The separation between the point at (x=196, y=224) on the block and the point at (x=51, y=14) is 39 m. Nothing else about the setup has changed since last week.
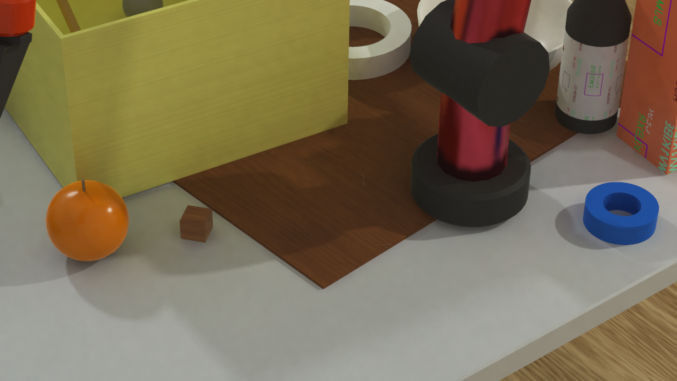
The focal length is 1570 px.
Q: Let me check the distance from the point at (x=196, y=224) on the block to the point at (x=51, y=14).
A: About 38.6 cm, going by the photo. Is 39 m a typo?
